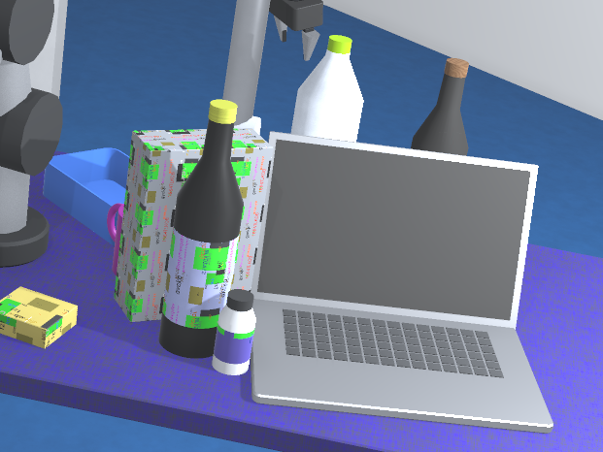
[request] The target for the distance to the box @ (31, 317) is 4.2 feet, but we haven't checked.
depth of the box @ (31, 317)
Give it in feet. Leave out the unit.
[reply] 5.1
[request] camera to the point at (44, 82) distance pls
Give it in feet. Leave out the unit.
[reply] 13.1
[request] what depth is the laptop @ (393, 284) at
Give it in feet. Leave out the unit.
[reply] 5.6
